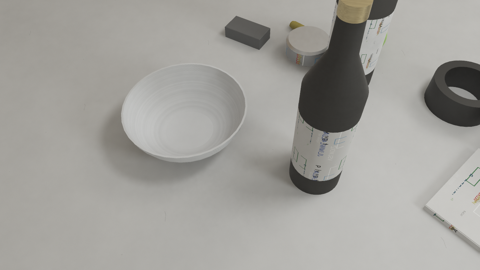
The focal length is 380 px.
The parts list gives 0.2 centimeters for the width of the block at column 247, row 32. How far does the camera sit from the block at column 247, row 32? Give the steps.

0.2 centimeters can't be right, so I'll go by the picture.
Real span ≈ 4.9 cm
Edge pixels: (243, 43), (251, 21)
Span in the image = √((251 - 243)² + (43 - 21)²) = 23 px
Distance = focal length × real span / span in the image = 380 × 4.9 / 23 = 81.0 cm
